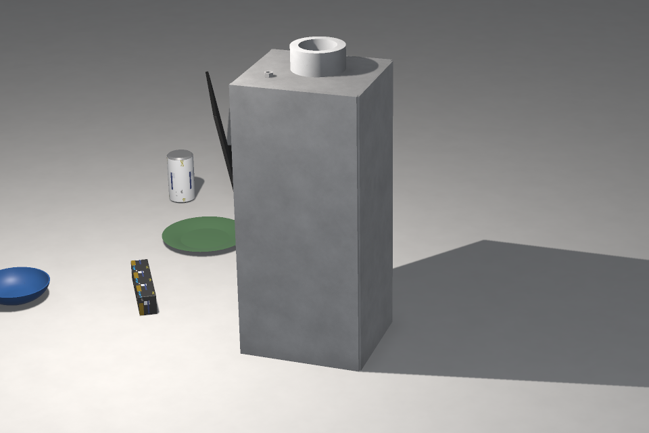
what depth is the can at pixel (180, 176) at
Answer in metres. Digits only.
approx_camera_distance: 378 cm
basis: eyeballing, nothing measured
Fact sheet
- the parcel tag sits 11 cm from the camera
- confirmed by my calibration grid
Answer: 3.85
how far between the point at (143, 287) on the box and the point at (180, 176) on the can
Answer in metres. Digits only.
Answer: 0.57
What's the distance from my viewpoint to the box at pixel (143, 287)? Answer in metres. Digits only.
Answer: 3.35
